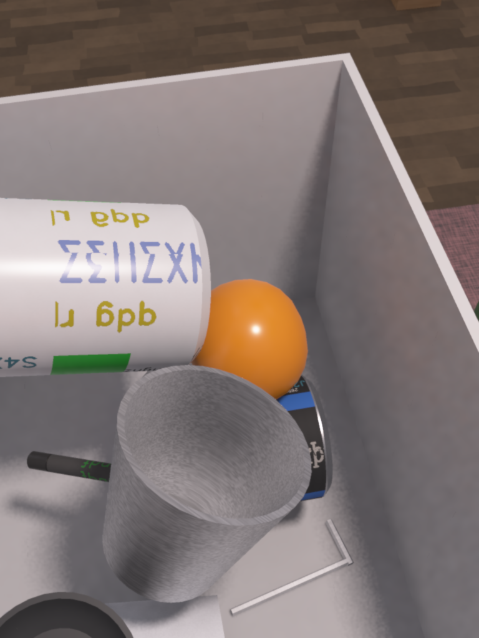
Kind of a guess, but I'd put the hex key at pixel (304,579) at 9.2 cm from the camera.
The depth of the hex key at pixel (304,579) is 44.2 cm.
